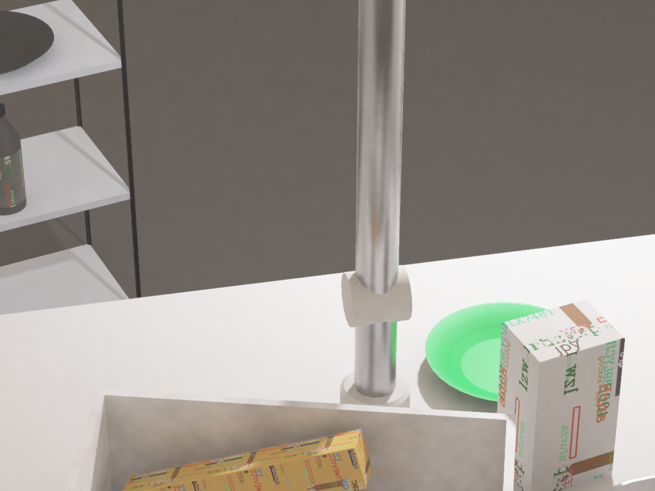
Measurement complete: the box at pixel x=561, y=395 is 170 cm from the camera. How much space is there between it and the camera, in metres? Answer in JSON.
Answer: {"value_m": 1.7}
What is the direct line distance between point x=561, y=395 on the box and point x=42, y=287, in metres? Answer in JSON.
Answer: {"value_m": 1.82}
